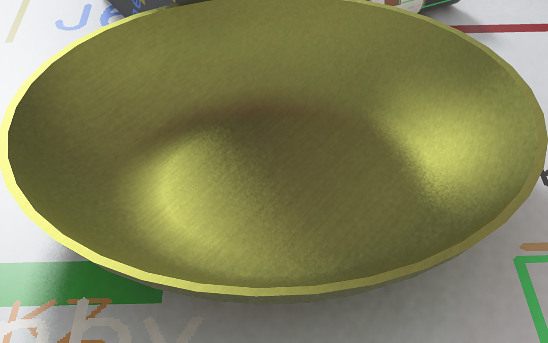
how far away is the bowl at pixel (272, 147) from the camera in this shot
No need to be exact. Approx. 34 cm
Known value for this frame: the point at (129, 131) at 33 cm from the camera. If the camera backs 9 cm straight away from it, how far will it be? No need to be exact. 42 cm
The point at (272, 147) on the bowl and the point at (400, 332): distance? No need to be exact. Approx. 9 cm
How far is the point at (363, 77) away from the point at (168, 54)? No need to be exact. Approx. 7 cm
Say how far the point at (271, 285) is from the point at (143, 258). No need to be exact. Approx. 4 cm
